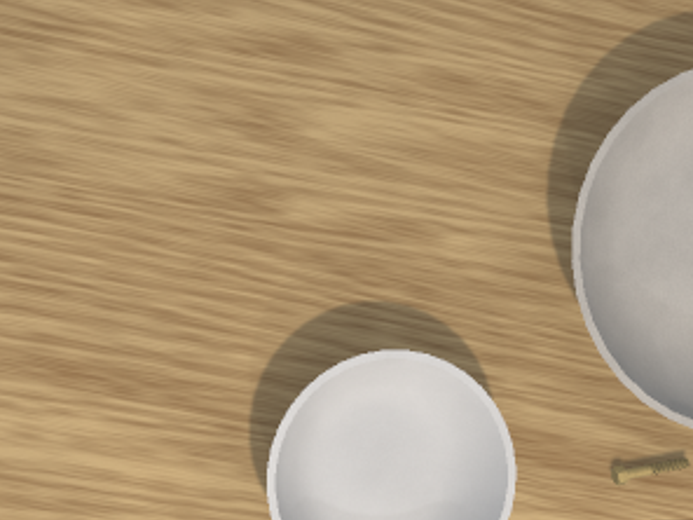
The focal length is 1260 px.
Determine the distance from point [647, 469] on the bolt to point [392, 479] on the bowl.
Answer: 0.099 m.
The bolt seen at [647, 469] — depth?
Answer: 0.485 m.
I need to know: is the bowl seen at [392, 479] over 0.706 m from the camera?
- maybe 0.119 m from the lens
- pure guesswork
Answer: No.
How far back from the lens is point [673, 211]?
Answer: 0.489 m.
